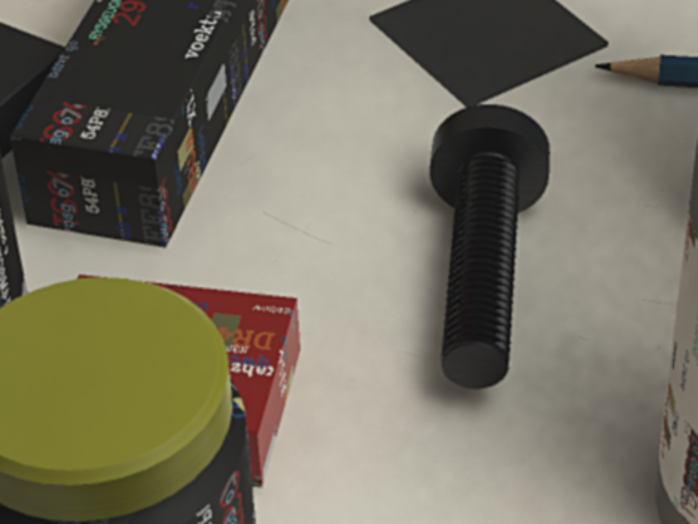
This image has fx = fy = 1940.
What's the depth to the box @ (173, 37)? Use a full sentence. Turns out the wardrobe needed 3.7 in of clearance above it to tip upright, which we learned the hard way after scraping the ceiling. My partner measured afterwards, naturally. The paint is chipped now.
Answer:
Measured from the camera, the box @ (173, 37) is 25 in away.
